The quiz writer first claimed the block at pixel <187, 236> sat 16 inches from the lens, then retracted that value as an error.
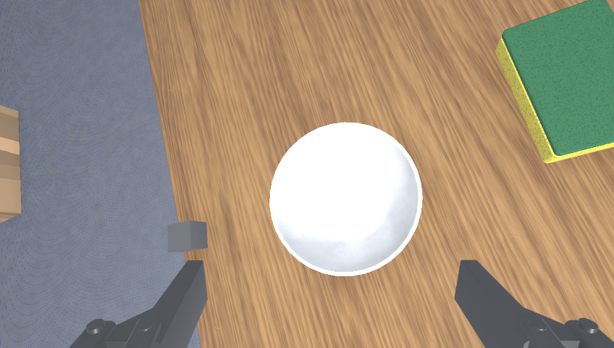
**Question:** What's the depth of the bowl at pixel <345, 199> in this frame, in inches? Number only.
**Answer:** 12.1

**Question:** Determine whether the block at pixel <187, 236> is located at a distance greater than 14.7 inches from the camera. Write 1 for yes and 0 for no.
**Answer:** 0

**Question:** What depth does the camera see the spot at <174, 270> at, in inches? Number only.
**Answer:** 53.7

